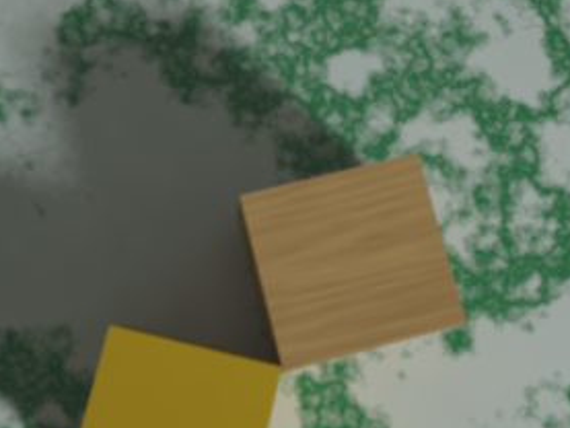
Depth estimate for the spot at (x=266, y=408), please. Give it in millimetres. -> 178
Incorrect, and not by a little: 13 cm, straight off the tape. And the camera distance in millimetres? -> 130
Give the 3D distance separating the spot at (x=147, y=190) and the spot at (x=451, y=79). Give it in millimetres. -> 64
